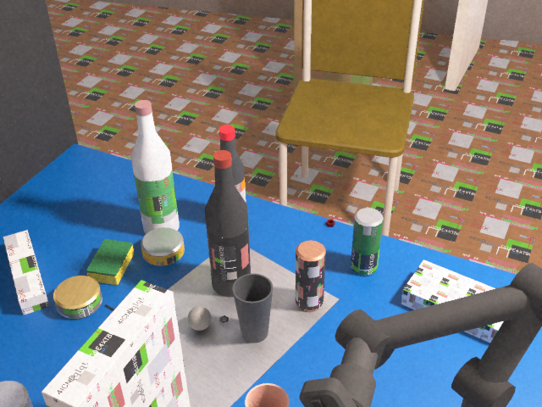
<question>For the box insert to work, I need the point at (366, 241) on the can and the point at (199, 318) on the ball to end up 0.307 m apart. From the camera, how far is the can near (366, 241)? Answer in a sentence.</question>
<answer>The distance from the camera to the can near (366, 241) is 1.309 m.</answer>
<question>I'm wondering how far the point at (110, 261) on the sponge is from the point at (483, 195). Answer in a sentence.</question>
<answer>From the point at (110, 261) on the sponge to the point at (483, 195) it is 1.896 m.</answer>
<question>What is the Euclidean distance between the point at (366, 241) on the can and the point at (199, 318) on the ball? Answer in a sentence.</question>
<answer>The straight-line distance between the point at (366, 241) on the can and the point at (199, 318) on the ball is 0.339 m.</answer>
